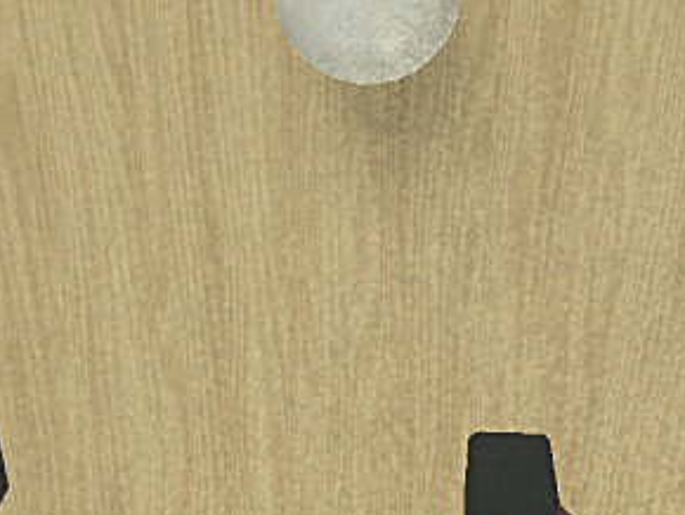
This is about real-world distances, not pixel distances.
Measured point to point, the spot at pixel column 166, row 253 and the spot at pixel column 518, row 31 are 16 centimetres apart.
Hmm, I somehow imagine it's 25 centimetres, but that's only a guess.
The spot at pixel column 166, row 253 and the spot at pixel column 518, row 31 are 16 centimetres apart.
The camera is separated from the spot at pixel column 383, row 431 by 41 centimetres.
